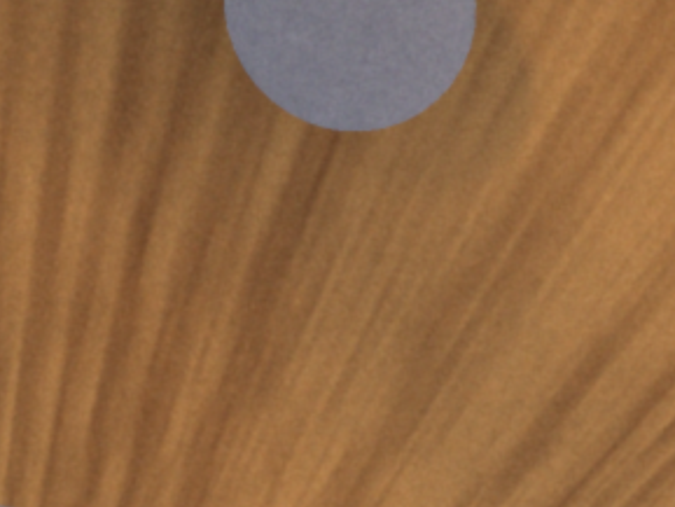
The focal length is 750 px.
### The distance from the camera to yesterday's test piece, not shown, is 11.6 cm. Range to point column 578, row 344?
Approximately 18.9 cm.

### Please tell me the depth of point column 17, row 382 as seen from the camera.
Approximately 21.4 cm.

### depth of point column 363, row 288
Approximately 18.4 cm.

